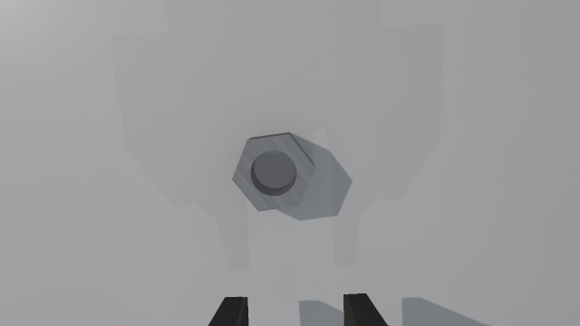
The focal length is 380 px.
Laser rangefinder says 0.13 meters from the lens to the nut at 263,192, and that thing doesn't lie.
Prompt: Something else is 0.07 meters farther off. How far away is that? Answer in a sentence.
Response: That comes to 0.2 meters.

